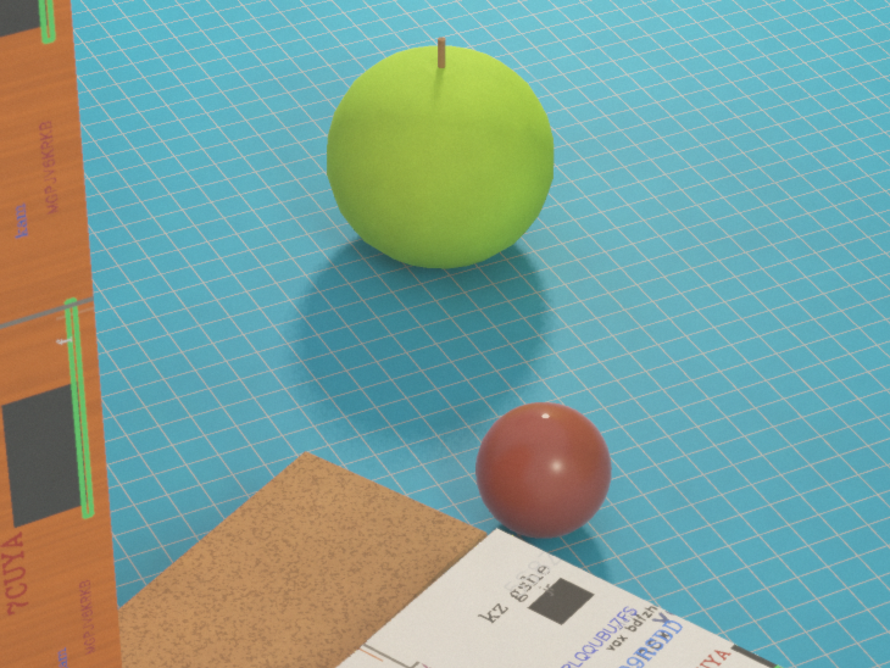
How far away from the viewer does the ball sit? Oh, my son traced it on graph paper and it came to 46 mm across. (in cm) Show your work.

True size = 4.6 cm (given)
Edge pixels: (476, 470), (611, 470)
Size in the image = 611 - 476 = 135 px
Focal length: about 2940 px
Distance from the camera = focal length * true size / size in the image = 2940 * 4.6 / 135 = 100.2 cm
